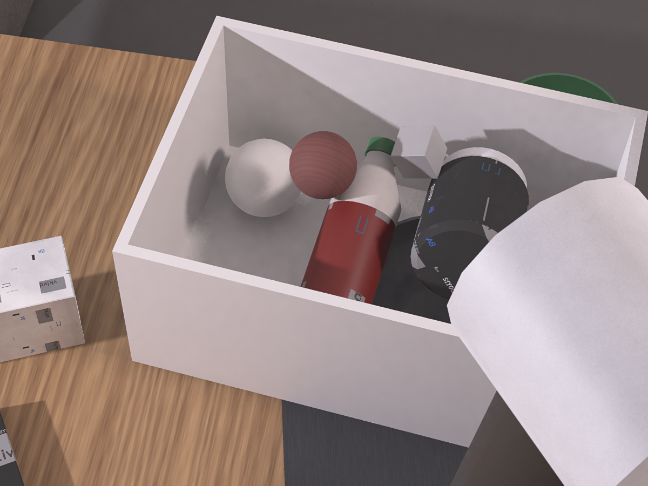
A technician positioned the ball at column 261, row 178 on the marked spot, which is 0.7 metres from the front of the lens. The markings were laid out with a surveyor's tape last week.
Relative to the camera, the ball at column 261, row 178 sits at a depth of 0.7 metres.
